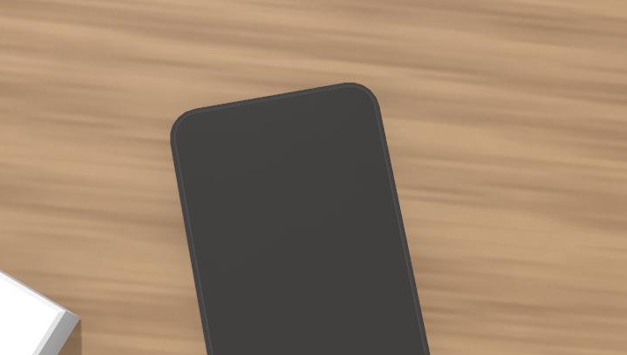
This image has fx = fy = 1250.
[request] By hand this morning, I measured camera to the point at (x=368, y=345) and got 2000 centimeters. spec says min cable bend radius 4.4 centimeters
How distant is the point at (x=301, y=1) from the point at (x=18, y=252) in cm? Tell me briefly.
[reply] Roughly 13.2 centimeters in a straight line.
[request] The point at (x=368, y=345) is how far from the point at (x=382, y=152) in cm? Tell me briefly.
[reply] Roughly 6.6 centimeters.
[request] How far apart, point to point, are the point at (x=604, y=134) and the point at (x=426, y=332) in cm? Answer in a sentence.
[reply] It's about 9.6 centimeters.
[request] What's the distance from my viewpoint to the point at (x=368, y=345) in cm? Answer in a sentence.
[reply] I think there's been a mix-up: it looks like 41.7 centimeters, not 2000 centimeters.
